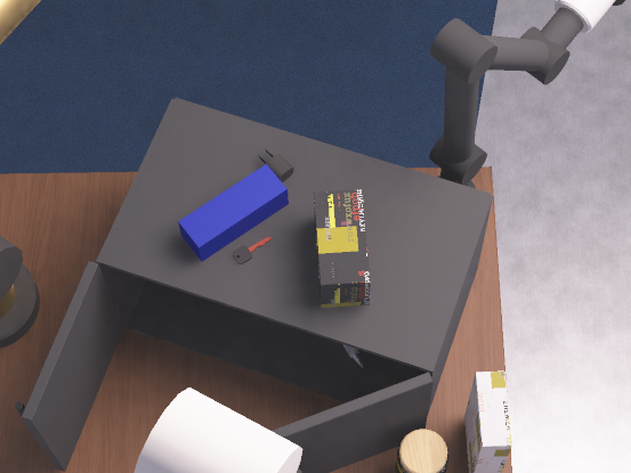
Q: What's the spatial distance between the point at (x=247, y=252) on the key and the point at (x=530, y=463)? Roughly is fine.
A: 50 in
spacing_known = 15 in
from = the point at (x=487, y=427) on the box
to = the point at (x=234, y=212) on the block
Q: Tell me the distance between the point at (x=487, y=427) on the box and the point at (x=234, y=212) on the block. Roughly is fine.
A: 15 in
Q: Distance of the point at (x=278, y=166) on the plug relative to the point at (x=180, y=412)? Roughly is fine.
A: 29 in
